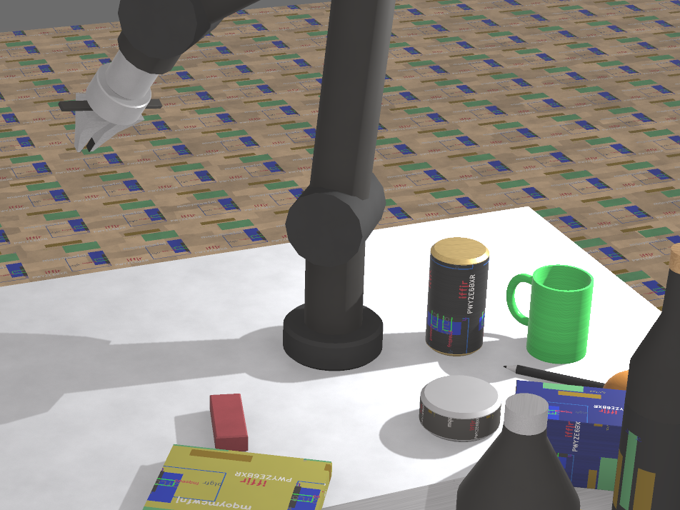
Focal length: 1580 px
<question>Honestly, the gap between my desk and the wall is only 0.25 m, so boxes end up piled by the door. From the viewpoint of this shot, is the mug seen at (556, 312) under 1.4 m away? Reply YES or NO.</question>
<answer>NO</answer>
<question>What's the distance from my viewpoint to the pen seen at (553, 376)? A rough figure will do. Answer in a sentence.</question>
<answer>Relative to the camera, the pen seen at (553, 376) sits at a depth of 1.7 m.</answer>
